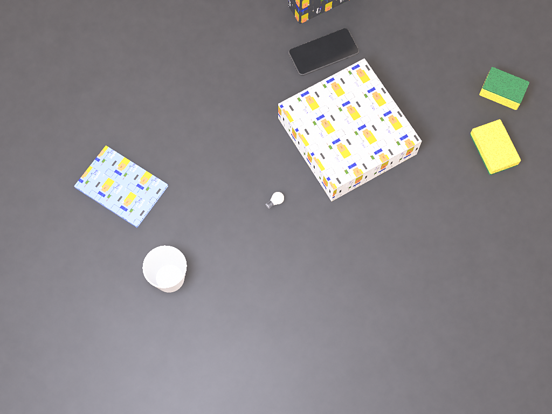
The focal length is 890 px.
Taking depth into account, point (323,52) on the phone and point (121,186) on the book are 0.57 metres apart.
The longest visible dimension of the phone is 0.16 metres.
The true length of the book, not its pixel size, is 0.17 metres.
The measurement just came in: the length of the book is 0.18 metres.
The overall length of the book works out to 0.18 metres.
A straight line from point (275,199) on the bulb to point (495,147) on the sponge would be 0.53 metres long.
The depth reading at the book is 2.07 metres.
